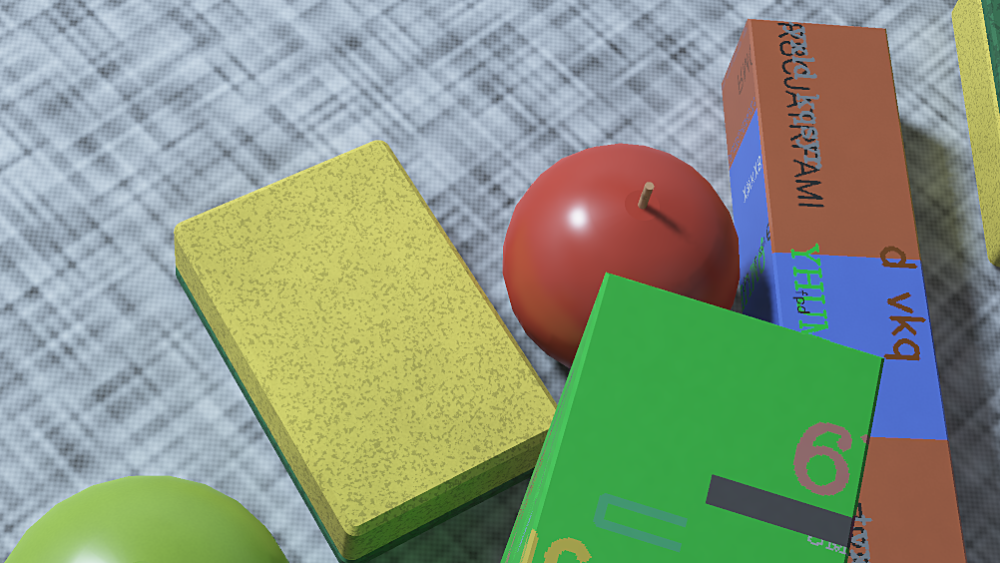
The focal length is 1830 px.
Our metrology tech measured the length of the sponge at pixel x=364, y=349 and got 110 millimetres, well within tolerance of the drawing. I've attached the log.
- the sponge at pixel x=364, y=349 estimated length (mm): 110
